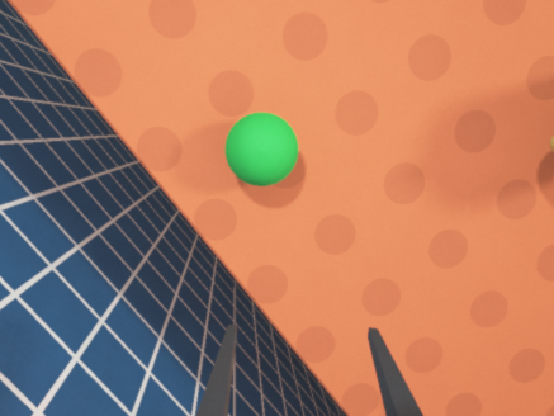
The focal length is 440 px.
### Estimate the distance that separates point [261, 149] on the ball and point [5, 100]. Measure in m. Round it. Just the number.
0.37

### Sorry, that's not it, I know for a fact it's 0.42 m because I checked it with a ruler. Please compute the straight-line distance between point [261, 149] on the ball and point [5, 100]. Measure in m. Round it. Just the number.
0.42

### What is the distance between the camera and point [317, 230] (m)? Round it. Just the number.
0.33

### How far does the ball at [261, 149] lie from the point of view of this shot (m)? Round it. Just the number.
0.27

